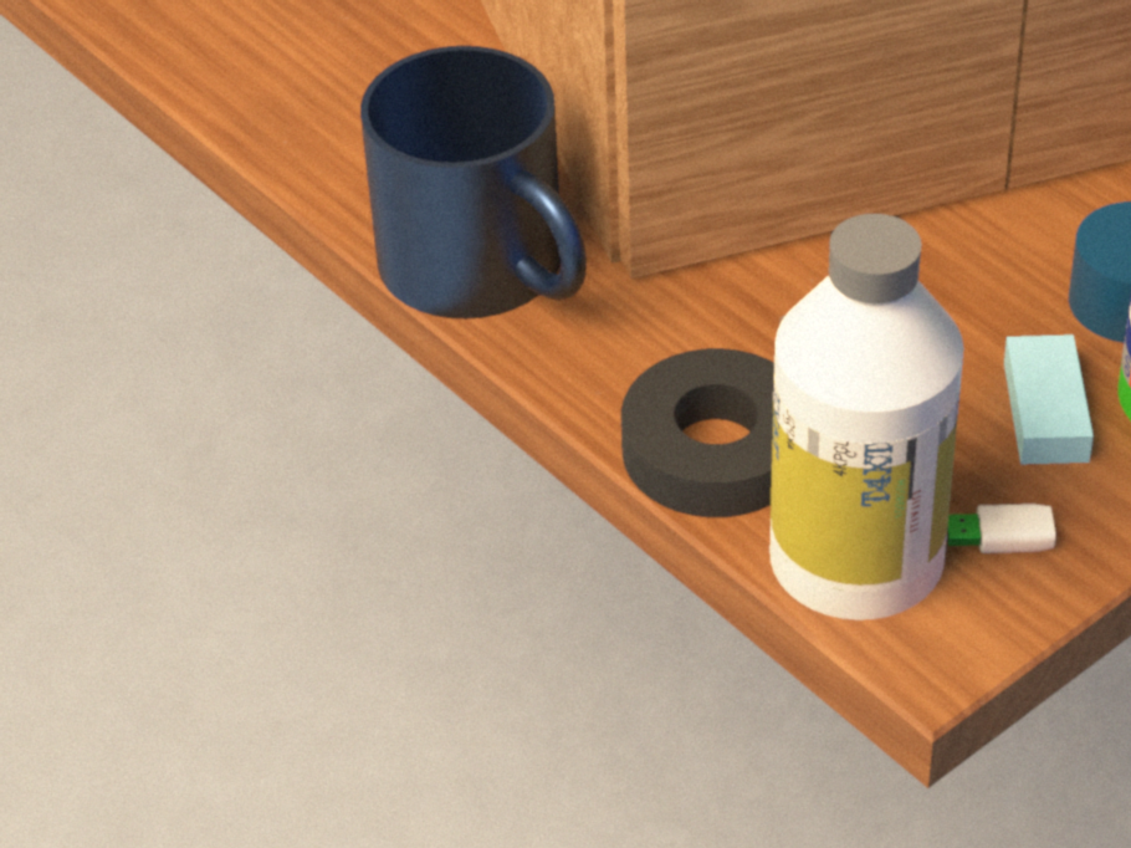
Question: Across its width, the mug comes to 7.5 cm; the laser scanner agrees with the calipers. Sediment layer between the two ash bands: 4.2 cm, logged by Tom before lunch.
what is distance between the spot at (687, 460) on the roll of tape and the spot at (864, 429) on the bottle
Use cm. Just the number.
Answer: 11.6

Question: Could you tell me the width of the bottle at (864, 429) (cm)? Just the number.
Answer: 6.3

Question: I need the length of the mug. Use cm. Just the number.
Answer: 10.9

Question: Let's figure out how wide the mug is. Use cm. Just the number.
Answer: 7.5

